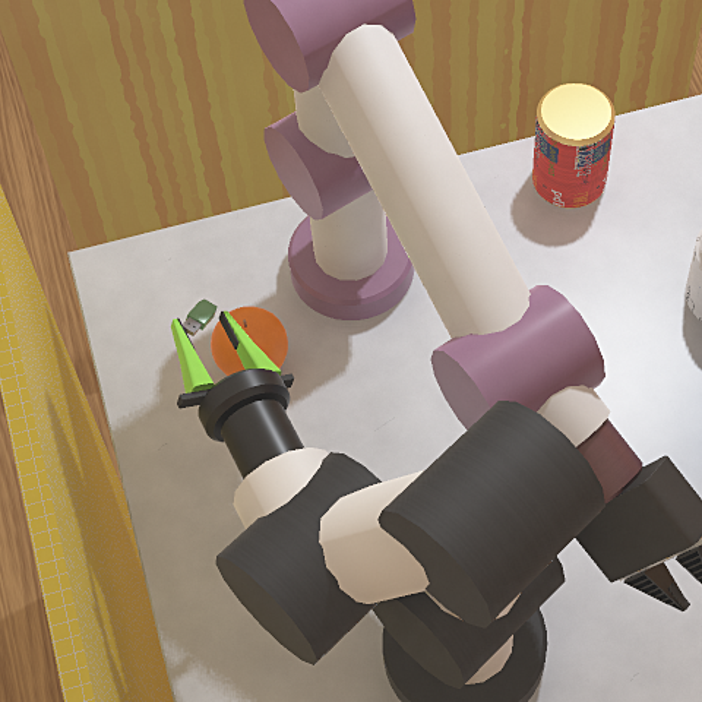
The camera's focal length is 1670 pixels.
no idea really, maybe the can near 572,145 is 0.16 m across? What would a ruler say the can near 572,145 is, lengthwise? 0.12 m
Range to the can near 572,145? 1.55 m
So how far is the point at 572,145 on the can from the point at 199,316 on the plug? 0.42 m
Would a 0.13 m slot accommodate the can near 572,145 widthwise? yes
